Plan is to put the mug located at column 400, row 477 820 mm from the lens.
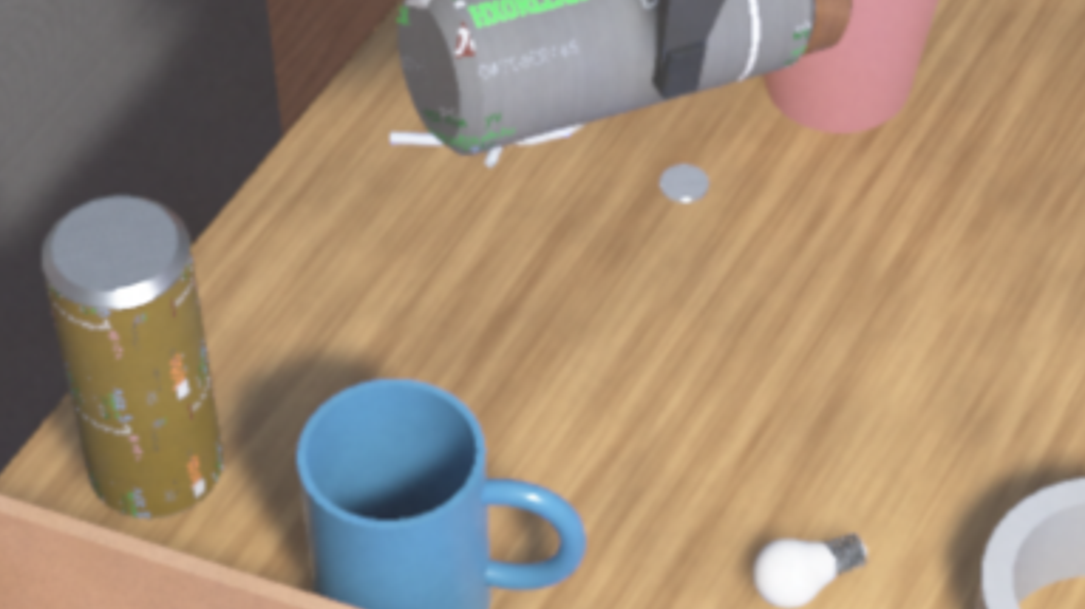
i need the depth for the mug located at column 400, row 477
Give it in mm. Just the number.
1133
